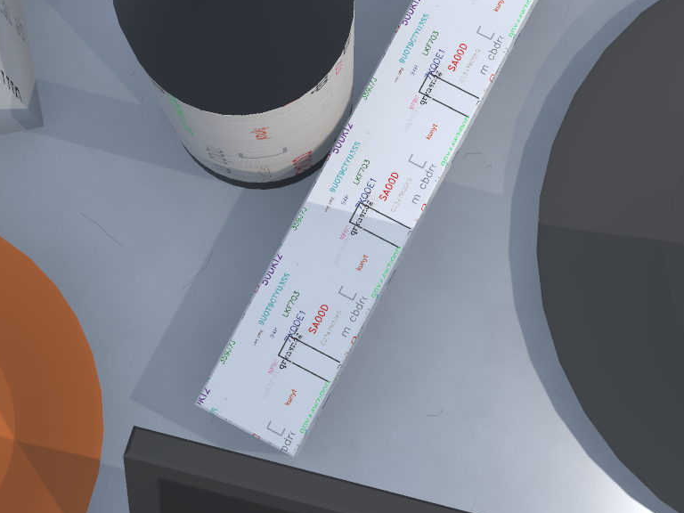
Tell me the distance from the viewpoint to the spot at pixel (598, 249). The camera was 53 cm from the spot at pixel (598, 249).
53 cm.
